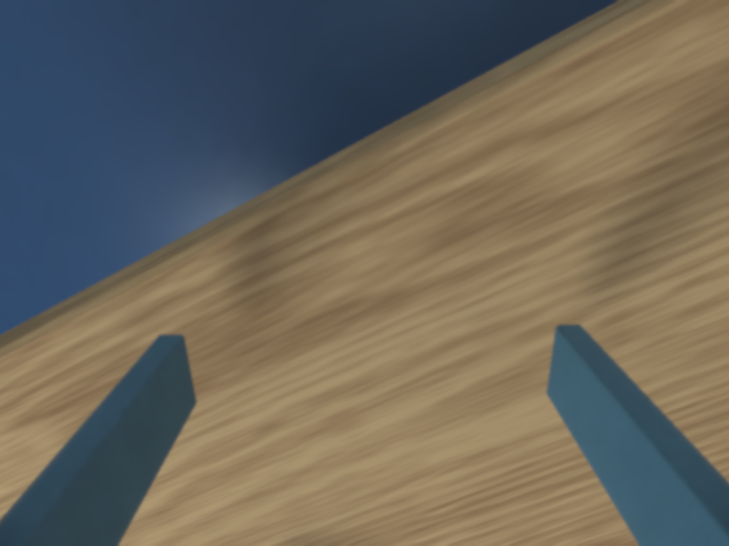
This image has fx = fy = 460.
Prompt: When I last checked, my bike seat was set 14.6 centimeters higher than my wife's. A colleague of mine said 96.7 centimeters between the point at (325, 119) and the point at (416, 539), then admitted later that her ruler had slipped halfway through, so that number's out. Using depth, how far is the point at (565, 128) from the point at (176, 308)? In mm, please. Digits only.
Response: 103

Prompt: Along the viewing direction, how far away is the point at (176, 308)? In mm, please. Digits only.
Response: 120

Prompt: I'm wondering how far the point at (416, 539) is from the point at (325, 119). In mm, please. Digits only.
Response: 774

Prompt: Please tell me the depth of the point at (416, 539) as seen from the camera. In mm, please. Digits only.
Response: 155

